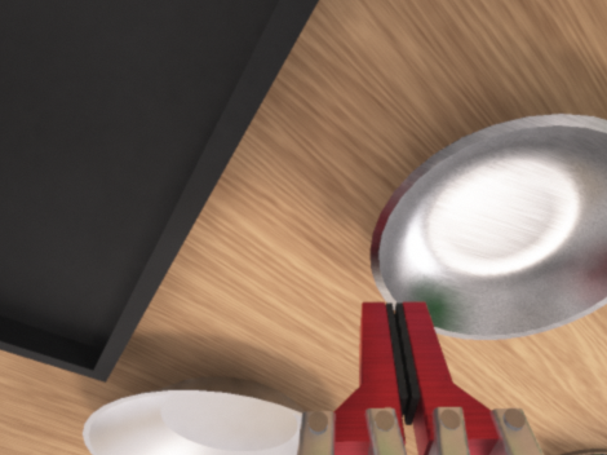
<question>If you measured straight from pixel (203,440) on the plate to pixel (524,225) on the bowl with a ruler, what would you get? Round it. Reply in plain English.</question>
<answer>The distance is about 24 centimeters.</answer>
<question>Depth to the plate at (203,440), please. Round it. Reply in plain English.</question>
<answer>Looks like 26 centimeters.</answer>
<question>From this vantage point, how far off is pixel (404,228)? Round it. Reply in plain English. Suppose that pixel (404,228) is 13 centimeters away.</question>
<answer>The camera is 13 centimeters from pixel (404,228).</answer>
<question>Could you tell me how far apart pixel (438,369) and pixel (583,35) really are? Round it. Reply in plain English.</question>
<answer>10 centimeters</answer>
